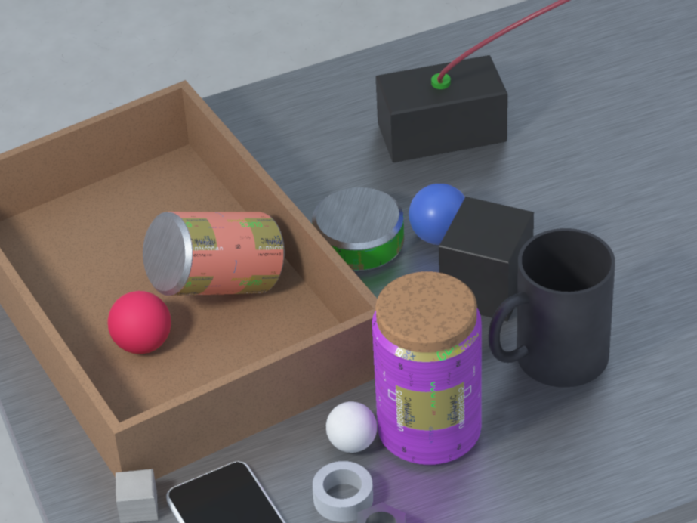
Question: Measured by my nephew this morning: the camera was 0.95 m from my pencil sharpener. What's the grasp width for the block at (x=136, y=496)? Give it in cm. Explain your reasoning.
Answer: Depth ≈ 164.4 cm
Edges: (116, 498), (156, 494)
Size in pixels = √((156 - 116)² + (498 - 494)²) = 40 px
Focal length ≈ 2010 px
Real size = depth × size in pixels / focal length = 164.4 × 40 / 2010 = 3.3 cm
